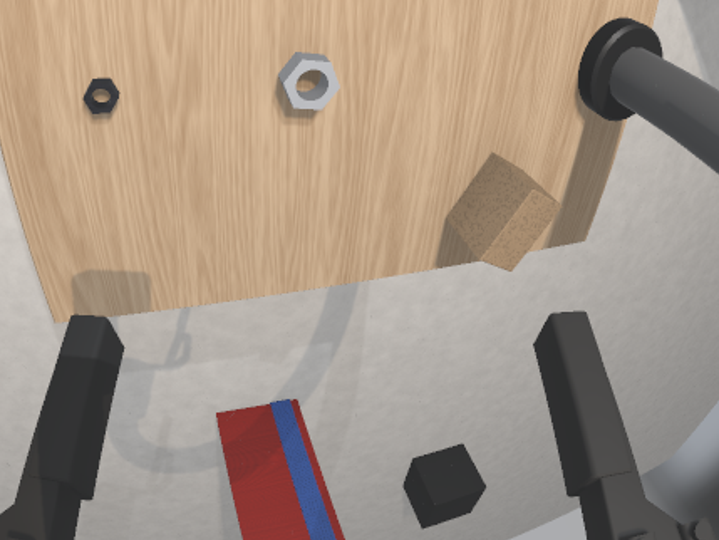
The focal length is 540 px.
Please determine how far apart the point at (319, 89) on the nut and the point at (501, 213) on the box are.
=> 16.7 centimeters
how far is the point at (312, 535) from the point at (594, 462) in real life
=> 156.8 centimeters
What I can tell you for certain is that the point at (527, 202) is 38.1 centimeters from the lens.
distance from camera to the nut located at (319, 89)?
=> 32.7 centimeters
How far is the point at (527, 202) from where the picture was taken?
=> 38.1 centimeters
